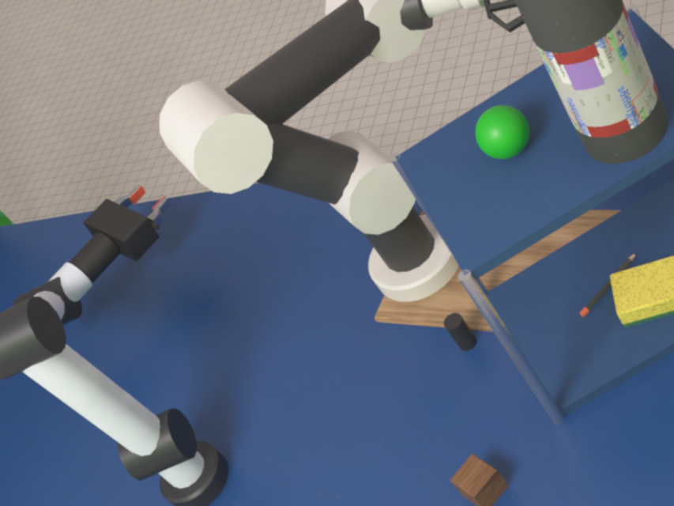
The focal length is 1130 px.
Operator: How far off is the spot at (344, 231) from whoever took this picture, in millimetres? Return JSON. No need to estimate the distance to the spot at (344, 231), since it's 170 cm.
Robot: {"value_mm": 1700}
